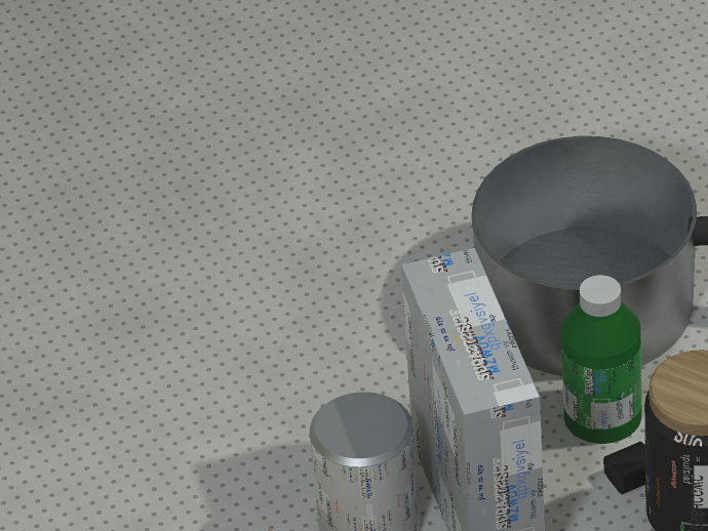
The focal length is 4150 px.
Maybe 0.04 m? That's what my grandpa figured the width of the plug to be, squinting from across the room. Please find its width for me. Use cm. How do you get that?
Depth: about 304.4 cm
Endpoints: (608, 477), (644, 462)
Size in pixels = sqrt((644 - 608)^2 + (477 - 462)^2) = 39 px
True size = depth * size in pixels / focal length = 304.4 * 39 / 4150 = 2.9 cm
